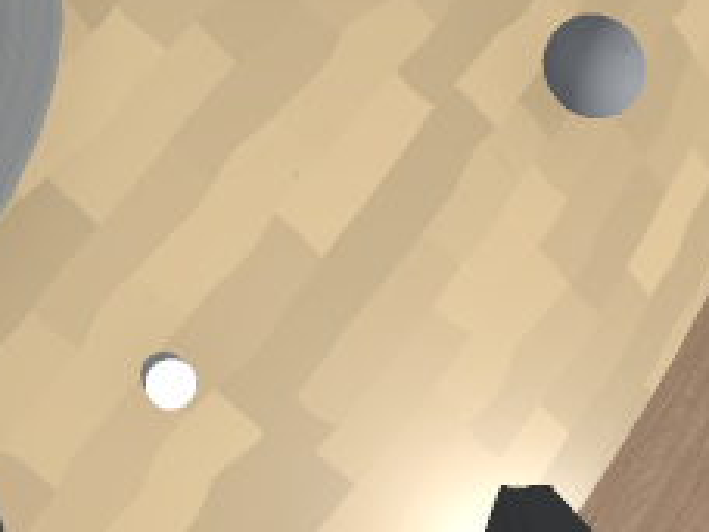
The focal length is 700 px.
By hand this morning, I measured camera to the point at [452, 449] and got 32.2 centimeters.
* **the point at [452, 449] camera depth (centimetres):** 32.2
